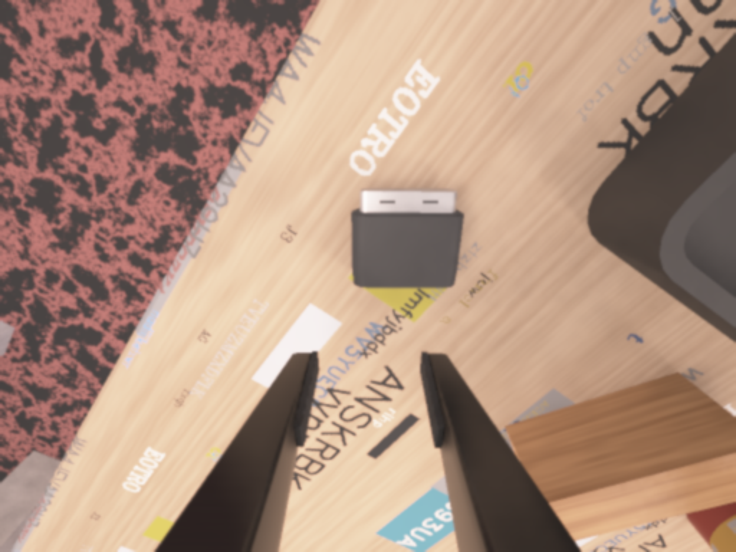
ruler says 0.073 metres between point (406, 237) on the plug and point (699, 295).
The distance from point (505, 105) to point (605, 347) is 0.093 metres.
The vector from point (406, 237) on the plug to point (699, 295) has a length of 0.073 metres.
